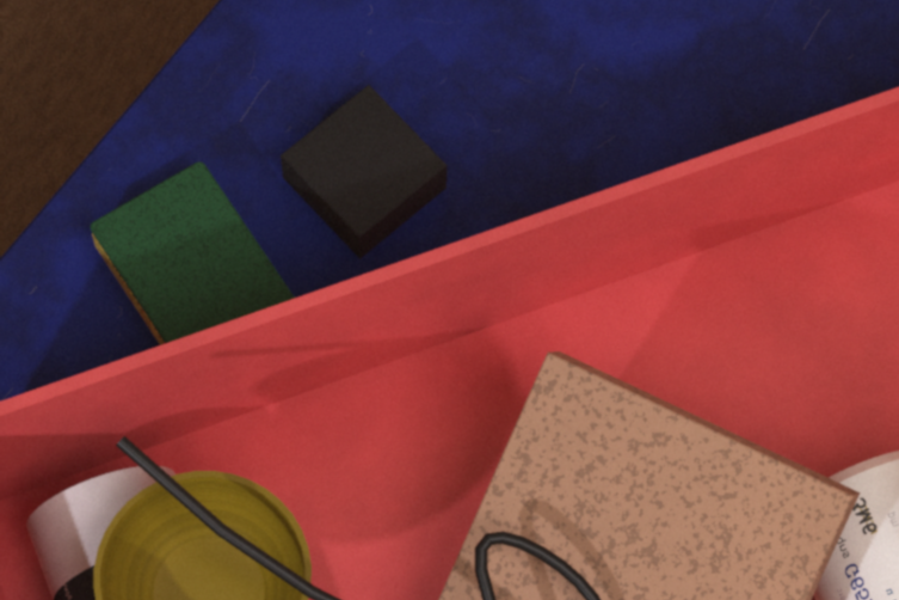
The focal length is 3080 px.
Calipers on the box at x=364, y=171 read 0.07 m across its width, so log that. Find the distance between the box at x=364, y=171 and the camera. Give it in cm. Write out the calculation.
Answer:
Physical size ≈ 7.0 cm (from the question)
Opposite edges: (317, 214), (410, 127)
Apparent size = √((410 − 317)² + (214 − 127)²) = 127 px
Depth = focal length × physical size ÷ apparent size = 3080 × 7.0 ÷ 127 = 169.8 cm
